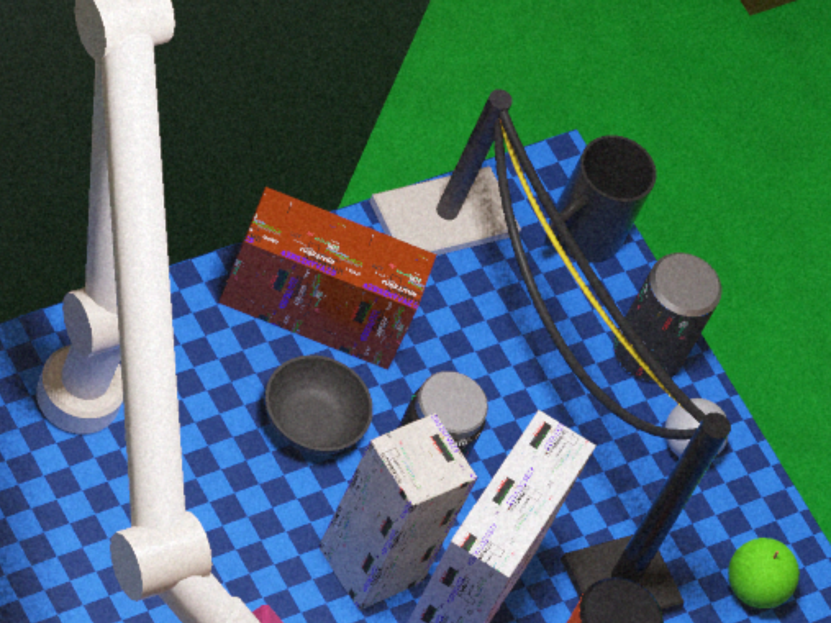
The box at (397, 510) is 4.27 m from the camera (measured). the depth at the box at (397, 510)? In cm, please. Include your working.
Distance: about 427.0 cm (given)
There's nothing to calculate: the depth is 427.0 cm.
